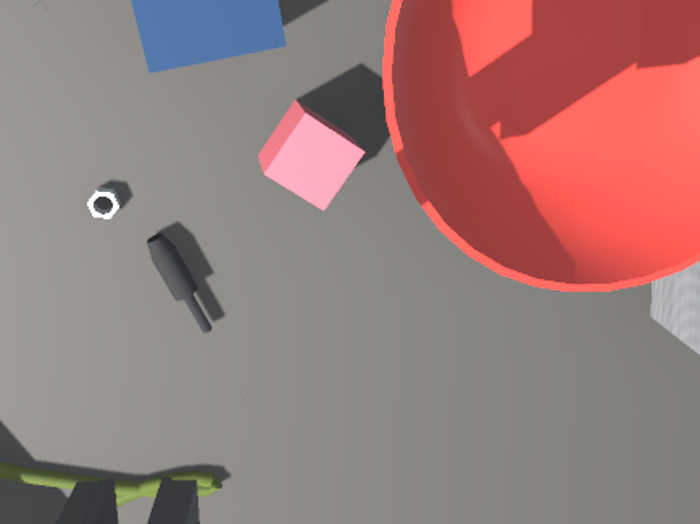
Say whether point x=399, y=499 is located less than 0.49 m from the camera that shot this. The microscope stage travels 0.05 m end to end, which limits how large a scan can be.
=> yes
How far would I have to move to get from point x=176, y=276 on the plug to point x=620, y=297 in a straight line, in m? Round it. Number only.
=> 0.19
